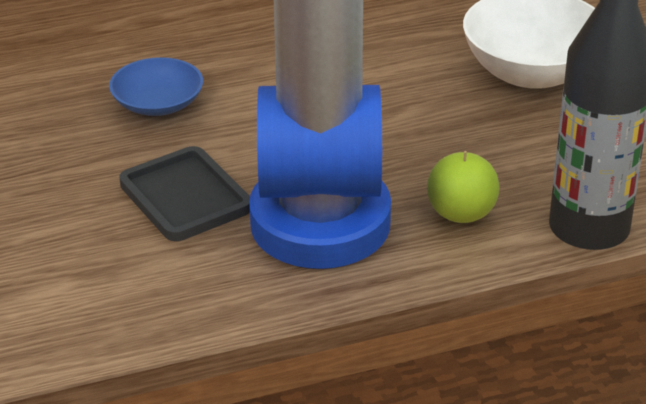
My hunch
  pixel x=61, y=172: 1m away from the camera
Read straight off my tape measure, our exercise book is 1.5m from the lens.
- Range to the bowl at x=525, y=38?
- It's roughly 1.64m from the lens.
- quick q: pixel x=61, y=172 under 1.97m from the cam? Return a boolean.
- True
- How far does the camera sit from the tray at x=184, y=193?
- The camera is 1.44m from the tray at x=184, y=193.
